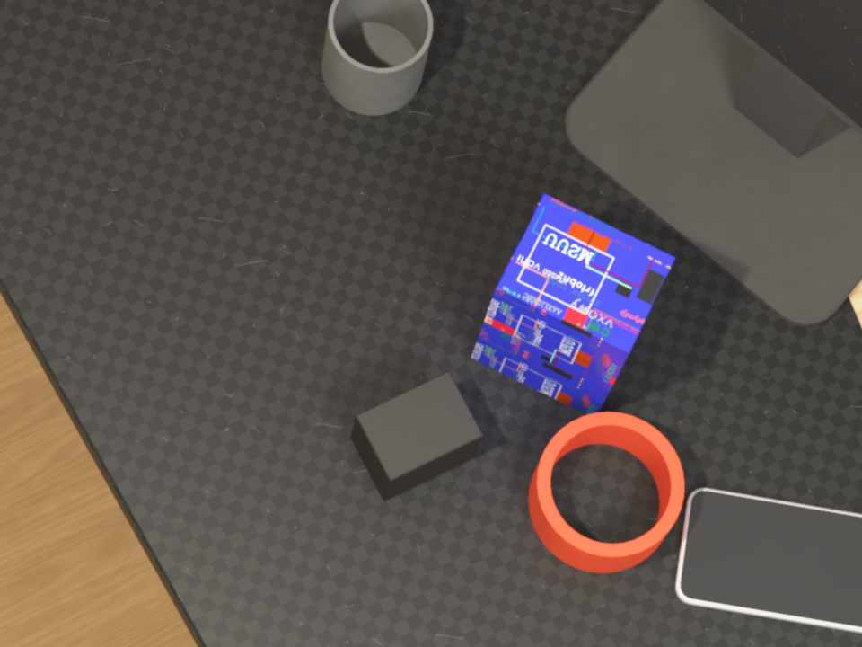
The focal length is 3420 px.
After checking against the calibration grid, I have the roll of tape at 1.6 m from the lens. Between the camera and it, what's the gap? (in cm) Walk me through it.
Distance from the camera = 160.0 cm (your figure)
Answer: 160.0 cm
